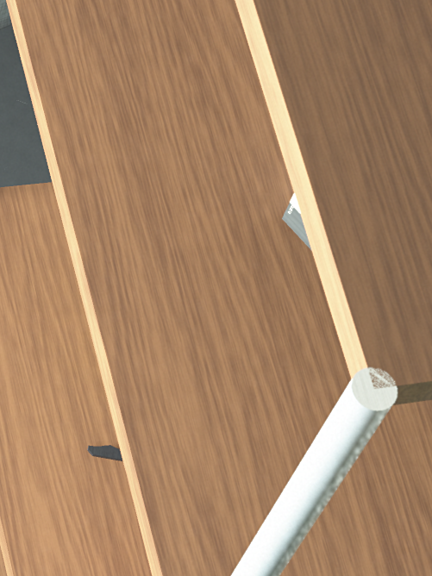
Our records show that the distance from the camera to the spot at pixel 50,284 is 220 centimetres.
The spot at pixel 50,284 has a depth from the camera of 220 centimetres.
